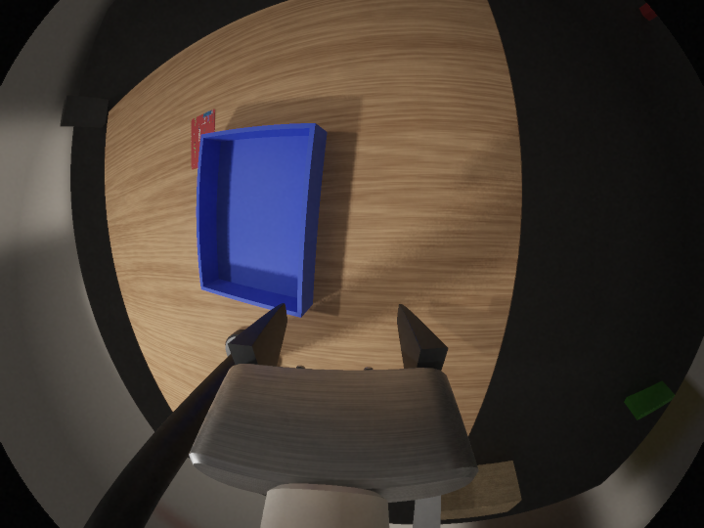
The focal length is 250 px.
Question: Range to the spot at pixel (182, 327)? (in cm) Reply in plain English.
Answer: 40.3 centimetres from the camera.

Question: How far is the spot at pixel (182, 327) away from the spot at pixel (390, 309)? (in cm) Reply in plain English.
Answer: ~41.2 centimetres

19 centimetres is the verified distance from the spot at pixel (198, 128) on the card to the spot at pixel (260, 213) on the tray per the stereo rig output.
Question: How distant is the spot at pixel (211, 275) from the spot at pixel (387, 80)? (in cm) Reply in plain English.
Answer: It comes to 35.6 centimetres.

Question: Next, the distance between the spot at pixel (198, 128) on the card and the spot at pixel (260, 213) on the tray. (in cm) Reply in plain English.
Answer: The stated value is 19 centimetres.

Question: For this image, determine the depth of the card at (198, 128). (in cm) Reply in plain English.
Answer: The camera is 29 centimetres from the card at (198, 128).

